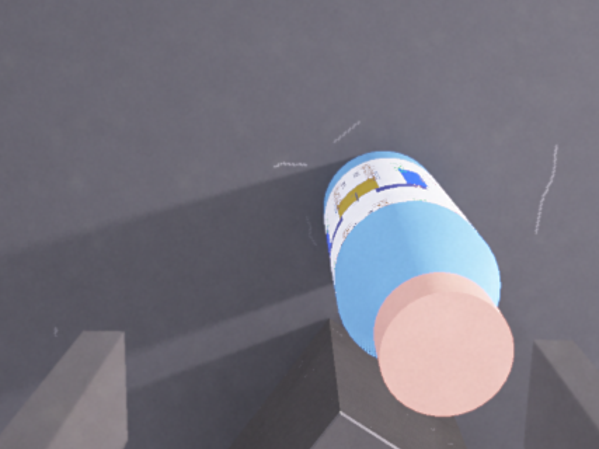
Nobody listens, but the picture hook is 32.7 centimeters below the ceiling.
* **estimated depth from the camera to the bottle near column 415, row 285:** 17.9 centimeters
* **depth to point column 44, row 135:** 29.6 centimeters
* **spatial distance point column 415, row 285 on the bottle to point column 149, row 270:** 15.6 centimeters
